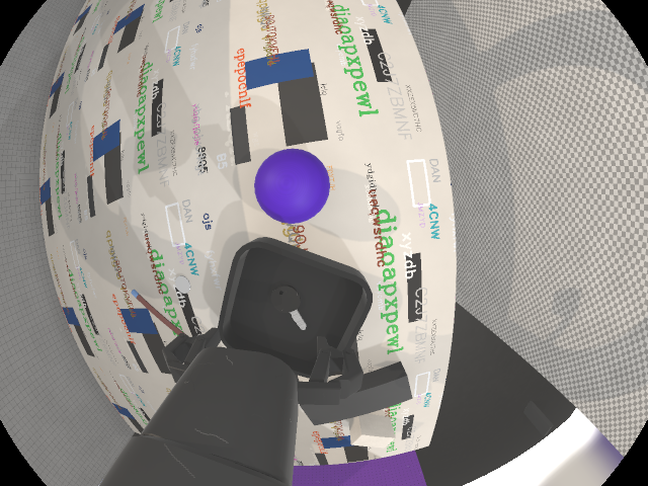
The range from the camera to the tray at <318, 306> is 0.211 metres.
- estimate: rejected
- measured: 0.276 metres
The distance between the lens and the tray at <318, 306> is 0.276 metres.
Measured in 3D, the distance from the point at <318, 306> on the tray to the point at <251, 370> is 0.173 metres.
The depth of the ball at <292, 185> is 0.183 metres.
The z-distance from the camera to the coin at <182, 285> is 0.274 metres.
